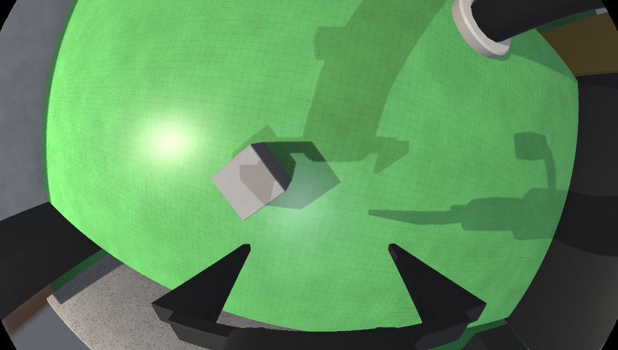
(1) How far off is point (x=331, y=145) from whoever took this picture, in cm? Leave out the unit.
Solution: 19.3
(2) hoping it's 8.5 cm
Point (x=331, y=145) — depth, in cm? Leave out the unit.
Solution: 19.3
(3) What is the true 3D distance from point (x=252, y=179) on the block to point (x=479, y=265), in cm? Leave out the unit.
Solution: 32.1
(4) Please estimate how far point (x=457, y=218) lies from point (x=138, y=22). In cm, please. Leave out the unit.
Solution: 48.1
